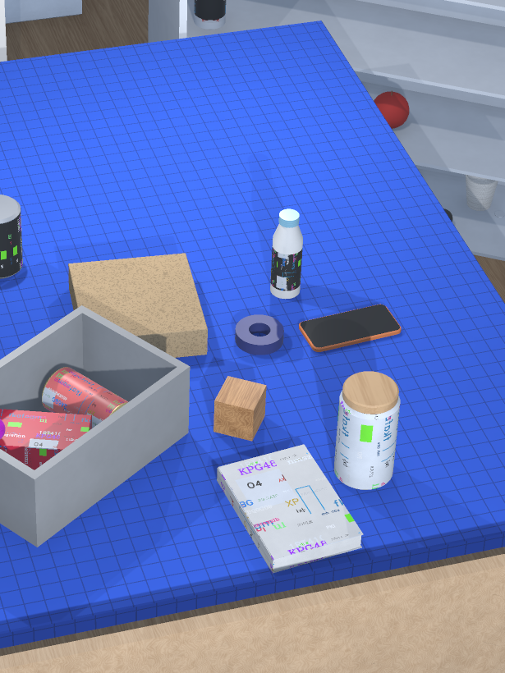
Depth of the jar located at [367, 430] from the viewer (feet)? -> 9
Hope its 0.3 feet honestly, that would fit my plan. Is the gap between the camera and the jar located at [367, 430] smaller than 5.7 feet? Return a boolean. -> False
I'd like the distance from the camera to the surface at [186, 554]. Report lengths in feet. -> 8.9
